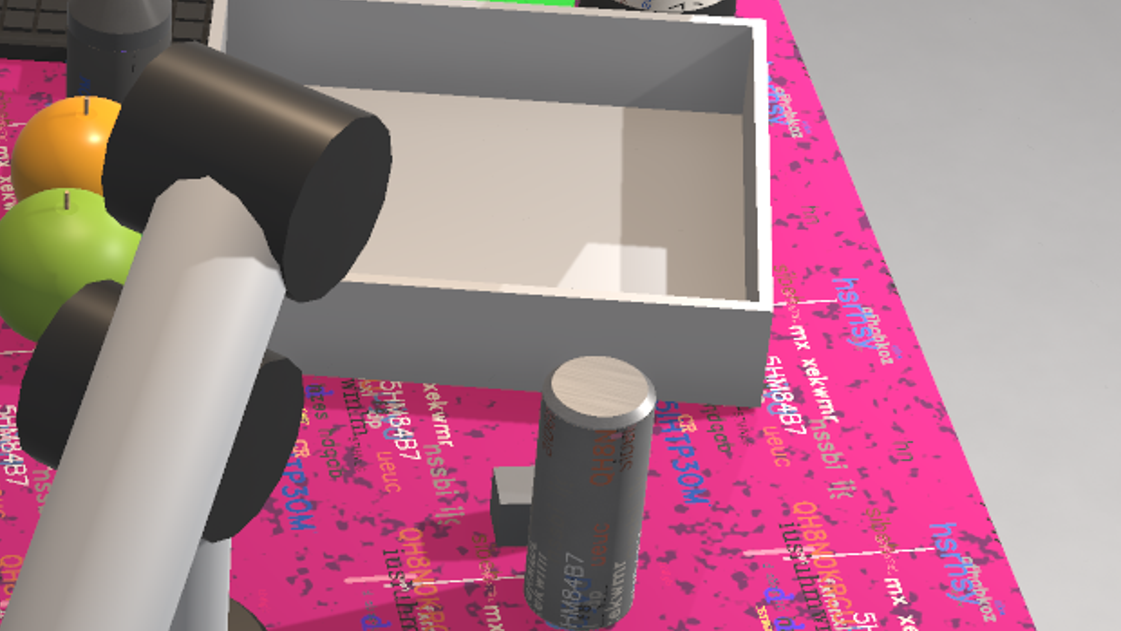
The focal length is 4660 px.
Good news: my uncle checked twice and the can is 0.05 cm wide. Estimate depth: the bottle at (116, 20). It's 2.49 m away.
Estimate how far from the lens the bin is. 2.51 m or so.
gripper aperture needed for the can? About 0.05 m, going by the photo. Is 0.05 cm a typo?
